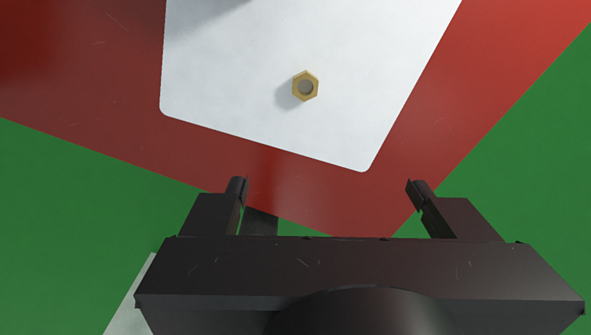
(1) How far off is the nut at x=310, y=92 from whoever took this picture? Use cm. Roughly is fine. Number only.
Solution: 40
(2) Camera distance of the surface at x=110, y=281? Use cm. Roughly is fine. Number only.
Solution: 171
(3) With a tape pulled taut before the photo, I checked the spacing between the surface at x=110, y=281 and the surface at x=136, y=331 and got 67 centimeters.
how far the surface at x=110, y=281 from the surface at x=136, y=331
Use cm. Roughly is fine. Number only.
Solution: 67
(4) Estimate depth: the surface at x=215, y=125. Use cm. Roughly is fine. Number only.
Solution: 44
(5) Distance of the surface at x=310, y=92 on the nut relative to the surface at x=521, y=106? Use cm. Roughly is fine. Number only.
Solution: 122
